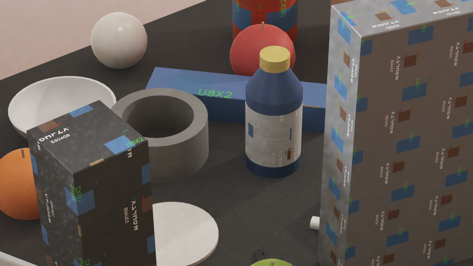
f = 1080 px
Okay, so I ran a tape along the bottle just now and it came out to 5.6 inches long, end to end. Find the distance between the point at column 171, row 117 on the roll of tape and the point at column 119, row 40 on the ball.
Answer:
Approximately 5.1 inches
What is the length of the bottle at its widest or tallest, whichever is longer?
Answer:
5.6 inches
